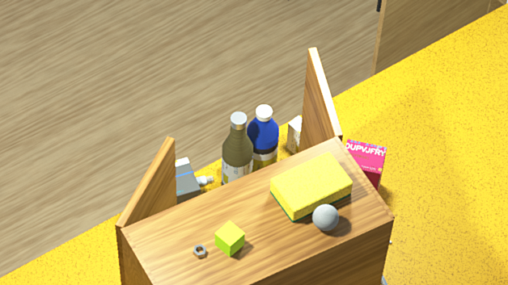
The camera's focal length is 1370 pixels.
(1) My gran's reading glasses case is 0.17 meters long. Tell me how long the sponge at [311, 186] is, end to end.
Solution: 0.12 meters.
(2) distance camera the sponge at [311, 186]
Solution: 2.23 meters.
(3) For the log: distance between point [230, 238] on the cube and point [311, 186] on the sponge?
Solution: 0.17 meters.
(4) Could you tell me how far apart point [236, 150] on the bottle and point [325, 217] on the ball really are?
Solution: 0.44 meters.
